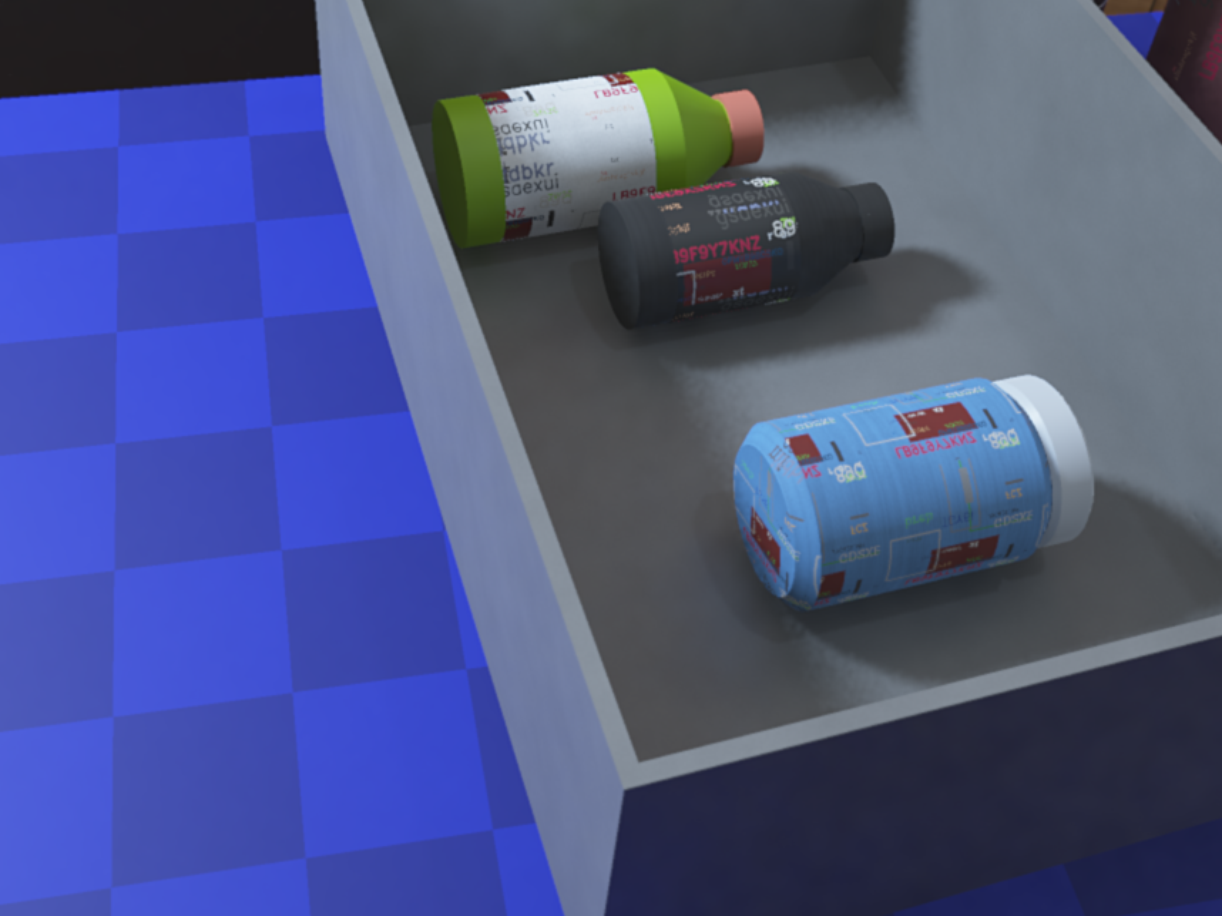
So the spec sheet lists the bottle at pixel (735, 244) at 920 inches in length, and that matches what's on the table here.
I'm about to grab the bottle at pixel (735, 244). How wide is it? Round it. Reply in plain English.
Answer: Something like 2 inches.
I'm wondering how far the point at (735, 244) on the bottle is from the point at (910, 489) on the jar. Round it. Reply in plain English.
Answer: They're about 5 inches apart.
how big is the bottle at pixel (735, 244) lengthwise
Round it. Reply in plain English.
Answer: It looks closer to 4 inches, so I'd double-check that 920 inches.
